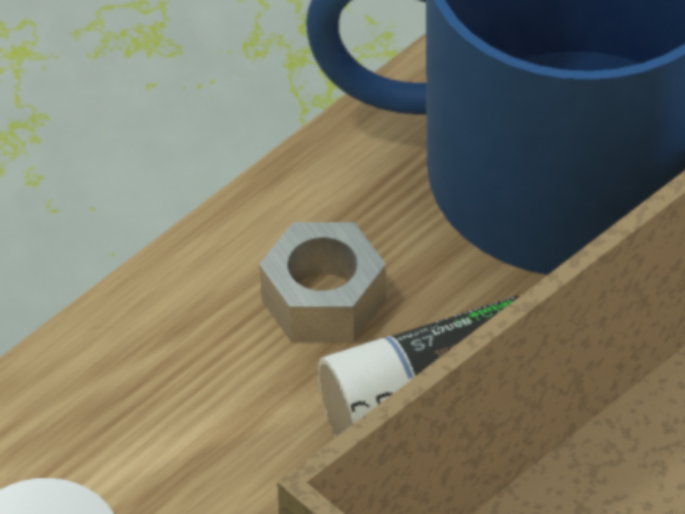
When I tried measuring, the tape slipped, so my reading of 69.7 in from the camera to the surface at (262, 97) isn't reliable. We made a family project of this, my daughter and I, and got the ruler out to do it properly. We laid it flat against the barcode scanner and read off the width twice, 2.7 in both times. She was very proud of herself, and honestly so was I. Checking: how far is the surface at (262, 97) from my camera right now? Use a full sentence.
Along the camera's viewing axis, the surface at (262, 97) is 91.5 in out.
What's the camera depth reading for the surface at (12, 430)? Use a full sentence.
Relative to the camera, the surface at (12, 430) sits at a depth of 48 in.
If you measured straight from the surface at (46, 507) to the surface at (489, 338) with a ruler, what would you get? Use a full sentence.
Taking depth into account, the surface at (46, 507) and the surface at (489, 338) are 13.4 in apart.
